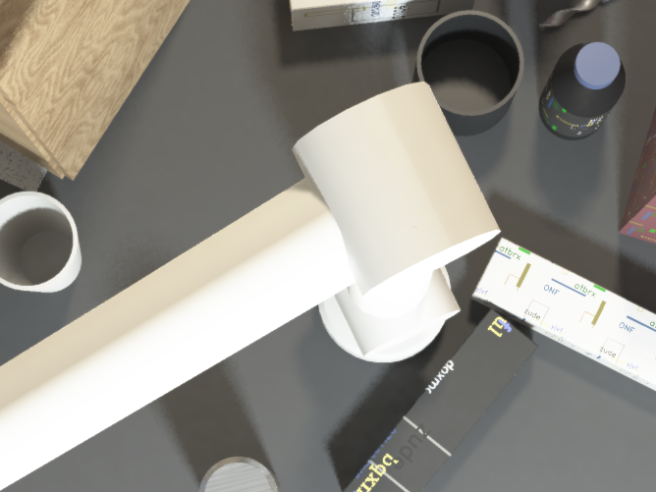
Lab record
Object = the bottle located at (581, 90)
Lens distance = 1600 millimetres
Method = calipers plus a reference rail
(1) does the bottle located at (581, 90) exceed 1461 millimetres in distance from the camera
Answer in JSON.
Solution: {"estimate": true}
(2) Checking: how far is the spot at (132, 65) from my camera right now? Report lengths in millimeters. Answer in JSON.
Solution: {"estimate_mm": 1688}
